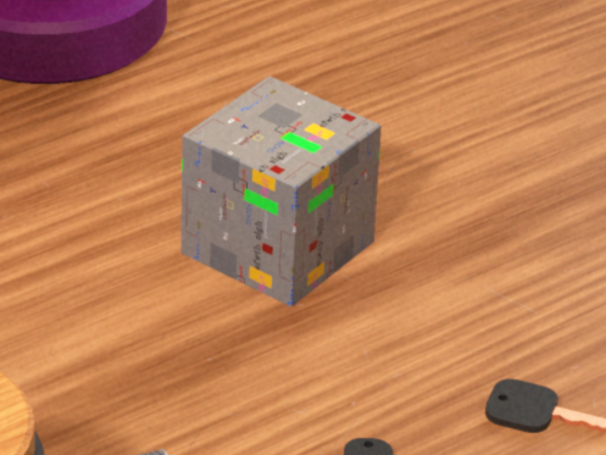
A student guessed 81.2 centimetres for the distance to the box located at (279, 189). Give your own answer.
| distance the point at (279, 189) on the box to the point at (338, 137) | 4.2 centimetres |
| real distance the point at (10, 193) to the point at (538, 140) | 25.2 centimetres |
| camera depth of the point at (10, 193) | 121.4 centimetres |
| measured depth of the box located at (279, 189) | 112.1 centimetres |
